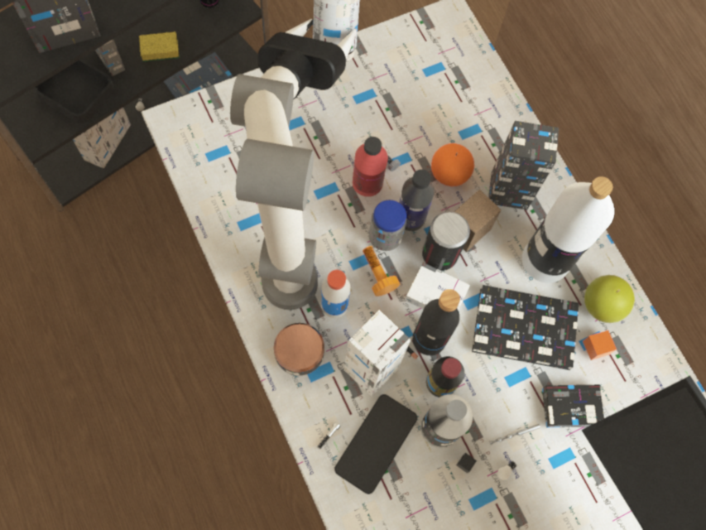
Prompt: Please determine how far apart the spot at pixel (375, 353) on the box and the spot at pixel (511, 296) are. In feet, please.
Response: 1.1 feet

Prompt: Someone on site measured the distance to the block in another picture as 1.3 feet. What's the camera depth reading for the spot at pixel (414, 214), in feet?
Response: 4.6 feet

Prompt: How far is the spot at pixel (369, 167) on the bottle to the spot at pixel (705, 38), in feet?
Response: 1.9 feet

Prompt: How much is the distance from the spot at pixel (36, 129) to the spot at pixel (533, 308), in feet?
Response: 4.7 feet

